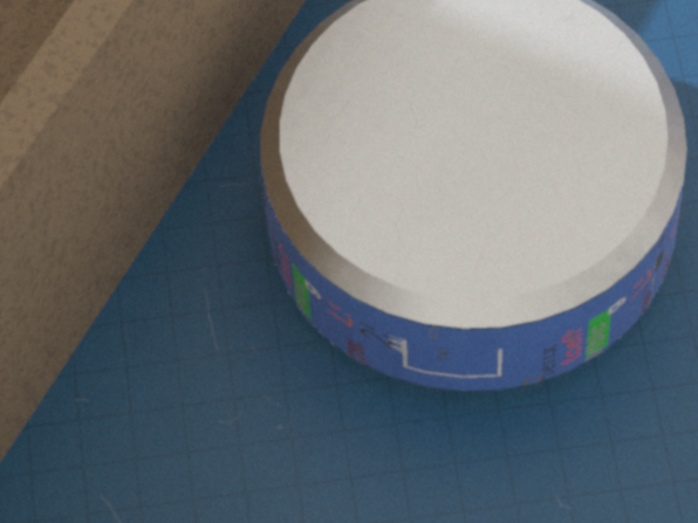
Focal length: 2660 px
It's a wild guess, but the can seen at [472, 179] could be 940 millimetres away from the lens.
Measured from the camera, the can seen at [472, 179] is 520 millimetres away.
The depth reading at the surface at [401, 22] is 540 millimetres.
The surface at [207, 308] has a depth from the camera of 548 millimetres.
